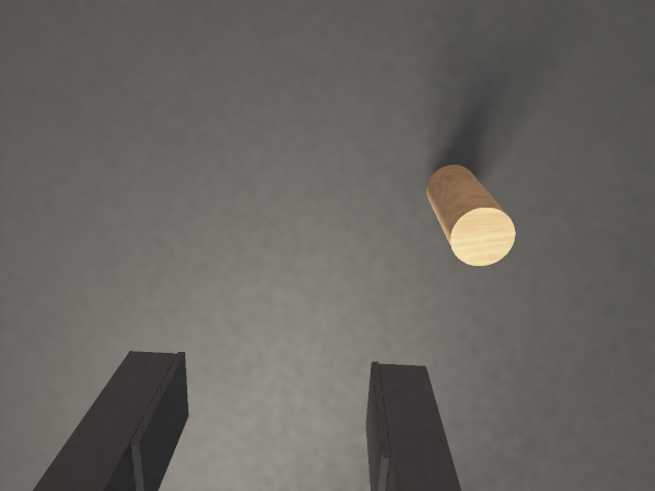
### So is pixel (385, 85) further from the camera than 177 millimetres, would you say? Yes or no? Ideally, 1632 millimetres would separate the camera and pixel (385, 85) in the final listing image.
Yes.

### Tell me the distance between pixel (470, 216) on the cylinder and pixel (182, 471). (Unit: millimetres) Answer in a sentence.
The 3D distance between pixel (470, 216) on the cylinder and pixel (182, 471) comes to 264 millimetres.

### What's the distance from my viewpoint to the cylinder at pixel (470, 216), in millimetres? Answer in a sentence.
The camera is separated from the cylinder at pixel (470, 216) by 195 millimetres.

